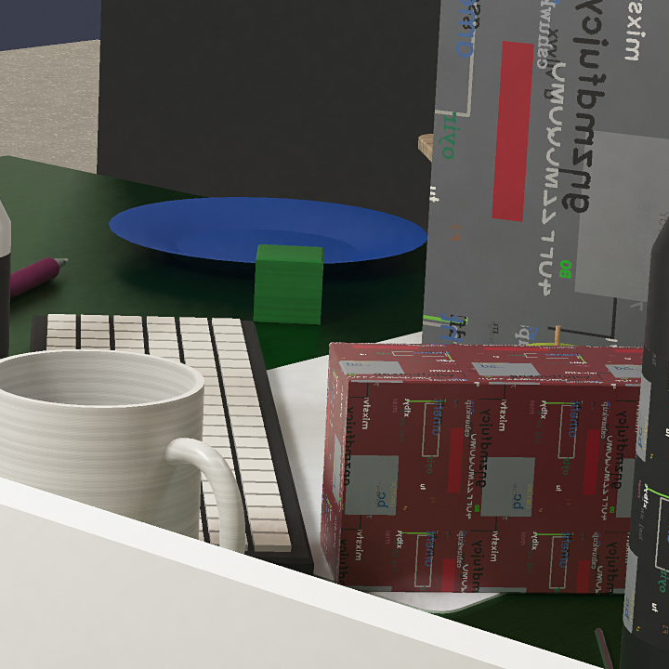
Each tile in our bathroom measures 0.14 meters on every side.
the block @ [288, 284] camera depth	1.7 meters
